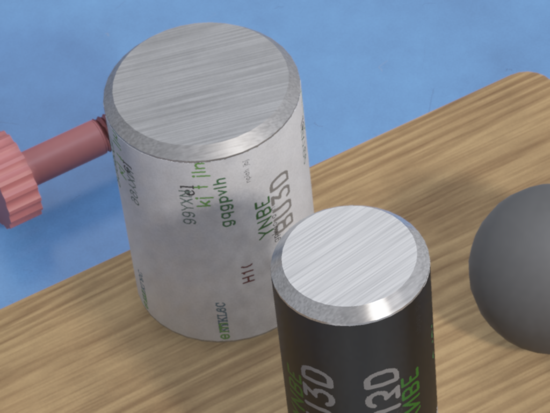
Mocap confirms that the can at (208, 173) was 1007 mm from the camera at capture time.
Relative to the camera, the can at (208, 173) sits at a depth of 1007 mm.
